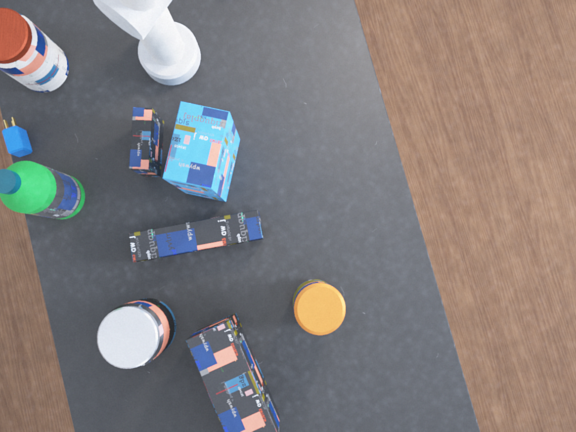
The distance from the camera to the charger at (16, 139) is 75.3 cm.
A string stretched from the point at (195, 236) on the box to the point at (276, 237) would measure 12.3 cm.
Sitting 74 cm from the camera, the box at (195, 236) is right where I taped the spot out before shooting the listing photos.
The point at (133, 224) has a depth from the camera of 78.1 cm.
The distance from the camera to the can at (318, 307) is 65.2 cm.
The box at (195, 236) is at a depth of 74 cm.
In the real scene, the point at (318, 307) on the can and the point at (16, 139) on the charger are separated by 51.3 cm, point to point.
